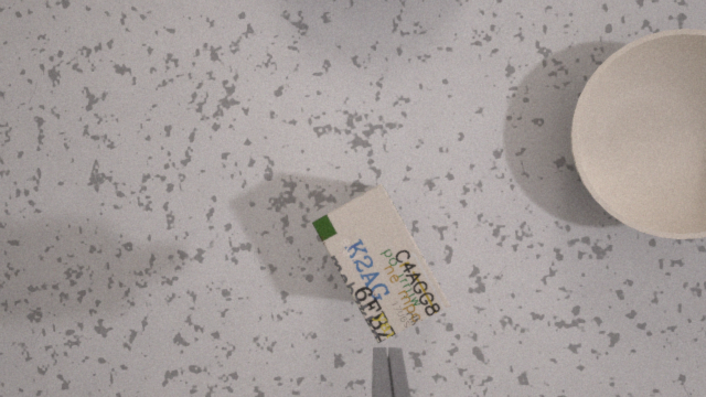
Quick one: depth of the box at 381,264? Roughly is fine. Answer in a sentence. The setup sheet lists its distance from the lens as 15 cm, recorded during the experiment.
Measured from the camera, the box at 381,264 is 15 cm away.

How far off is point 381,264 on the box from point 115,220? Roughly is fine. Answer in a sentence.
The segment joining point 381,264 on the box and point 115,220 has a length of 16 cm.

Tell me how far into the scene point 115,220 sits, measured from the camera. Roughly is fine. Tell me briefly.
The camera sees point 115,220 at a depth of 22 cm.

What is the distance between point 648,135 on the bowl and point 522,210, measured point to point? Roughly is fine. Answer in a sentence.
A straight line from point 648,135 on the bowl to point 522,210 would be 7 cm long.

